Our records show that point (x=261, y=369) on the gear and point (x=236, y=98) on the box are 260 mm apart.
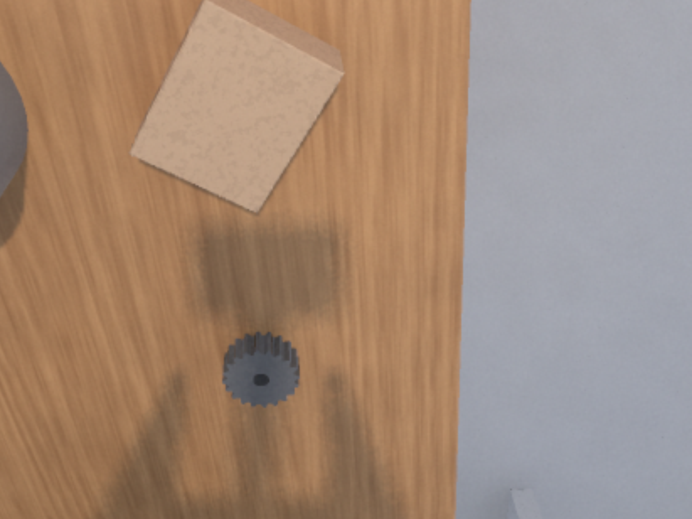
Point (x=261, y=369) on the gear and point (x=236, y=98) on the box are 260 mm apart.
